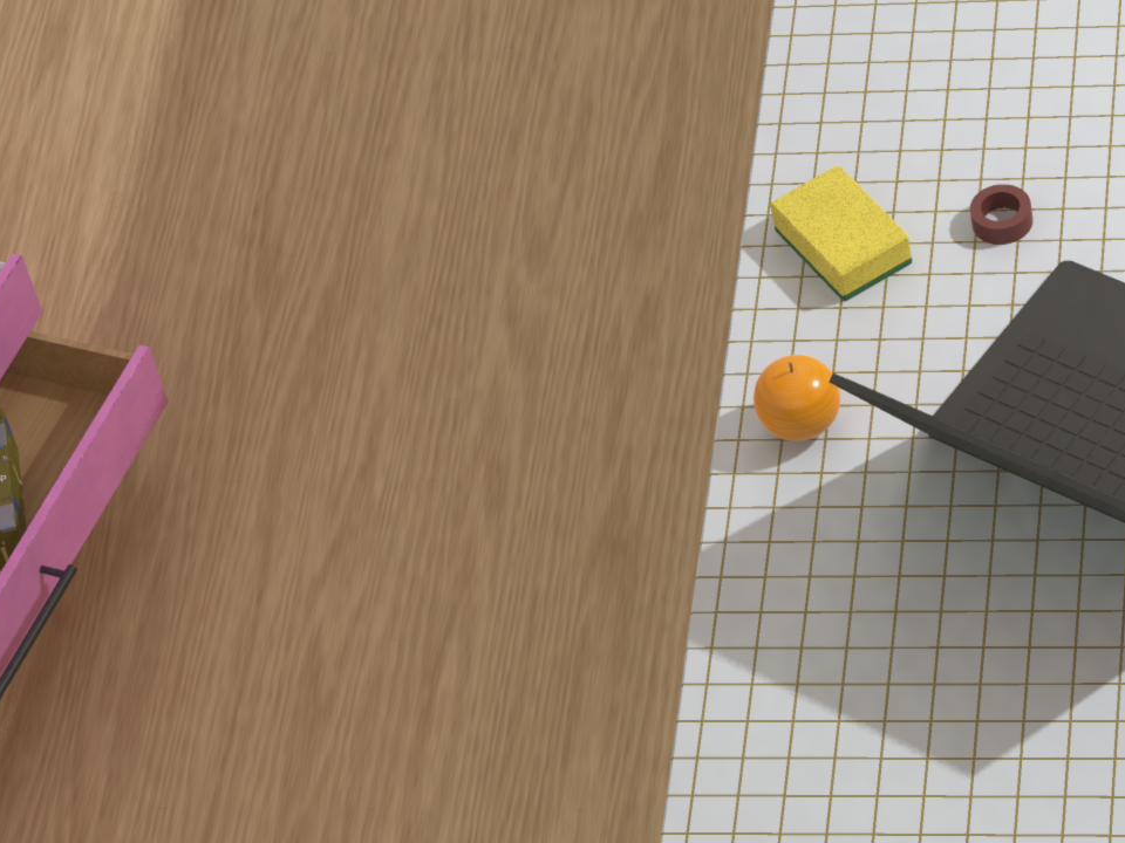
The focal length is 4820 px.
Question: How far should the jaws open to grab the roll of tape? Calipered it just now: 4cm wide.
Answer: 4cm.

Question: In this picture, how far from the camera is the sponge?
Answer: 323cm.

